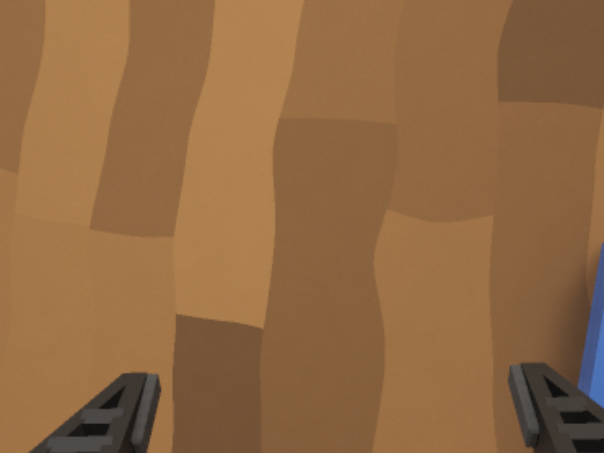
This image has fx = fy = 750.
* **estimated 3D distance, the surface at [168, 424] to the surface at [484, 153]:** 142mm
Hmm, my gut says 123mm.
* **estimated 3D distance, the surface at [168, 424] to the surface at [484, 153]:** 142mm
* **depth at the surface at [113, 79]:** 281mm
